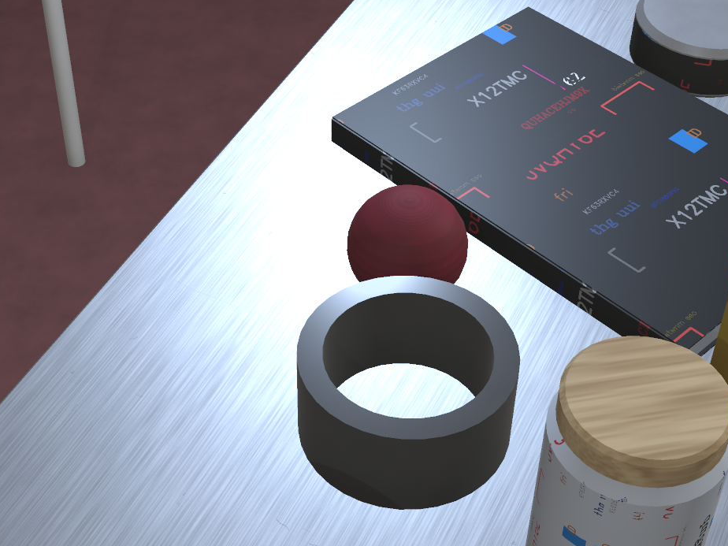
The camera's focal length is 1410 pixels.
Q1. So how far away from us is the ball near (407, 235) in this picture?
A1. About 0.668m.

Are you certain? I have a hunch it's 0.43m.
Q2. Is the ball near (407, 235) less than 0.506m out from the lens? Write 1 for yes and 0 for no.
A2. 0

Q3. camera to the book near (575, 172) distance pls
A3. It's 0.763m away.

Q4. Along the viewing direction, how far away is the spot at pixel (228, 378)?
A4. The depth is 0.672m.

